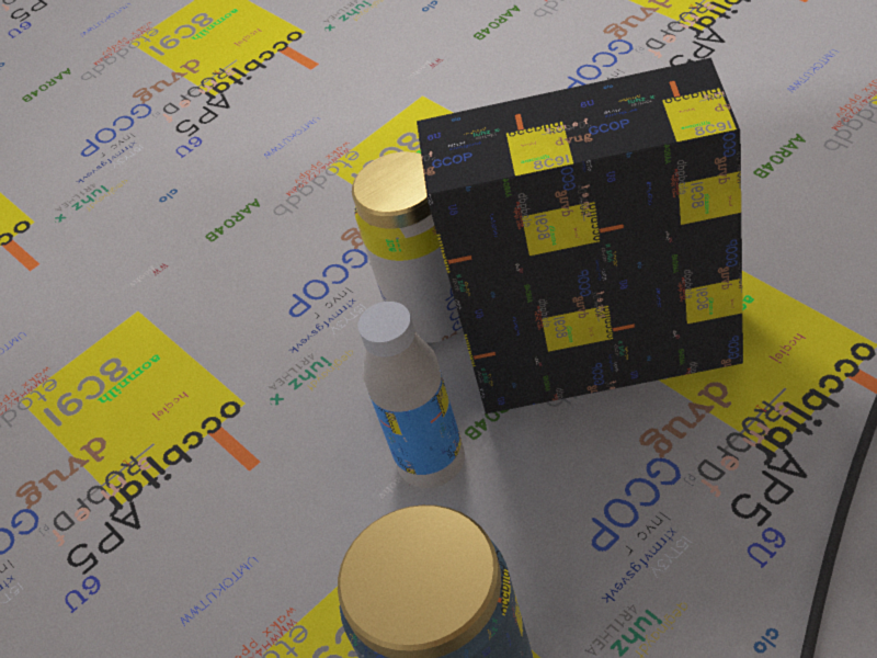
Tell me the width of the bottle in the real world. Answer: 1.7 in
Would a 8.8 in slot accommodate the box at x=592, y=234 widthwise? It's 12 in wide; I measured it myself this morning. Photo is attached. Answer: no
